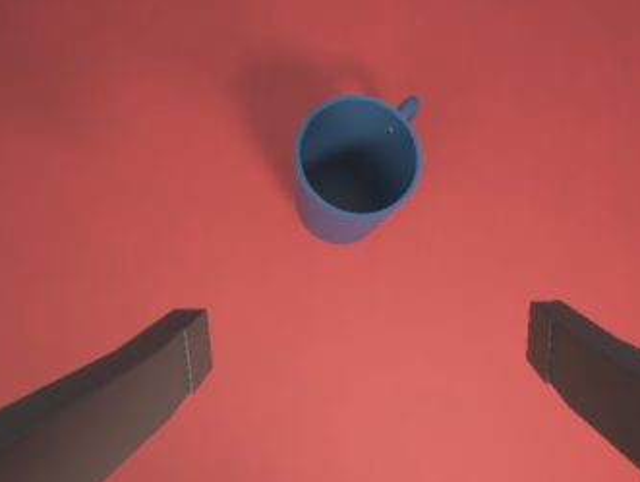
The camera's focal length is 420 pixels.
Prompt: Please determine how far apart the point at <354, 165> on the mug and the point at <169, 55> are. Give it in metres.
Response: 0.168 metres

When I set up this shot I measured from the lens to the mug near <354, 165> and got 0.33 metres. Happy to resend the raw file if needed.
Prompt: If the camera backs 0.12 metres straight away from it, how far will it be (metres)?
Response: 0.45 metres

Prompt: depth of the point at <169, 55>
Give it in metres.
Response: 0.339 metres

